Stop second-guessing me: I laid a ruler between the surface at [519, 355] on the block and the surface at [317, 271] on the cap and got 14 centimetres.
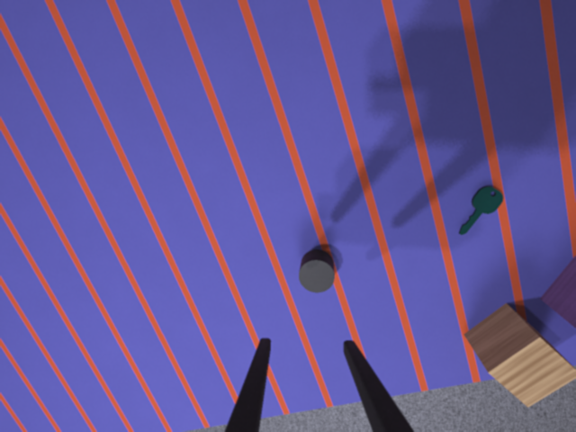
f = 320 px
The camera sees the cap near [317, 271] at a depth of 22.5 centimetres.
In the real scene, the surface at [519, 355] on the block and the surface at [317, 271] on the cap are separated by 14 centimetres, point to point.
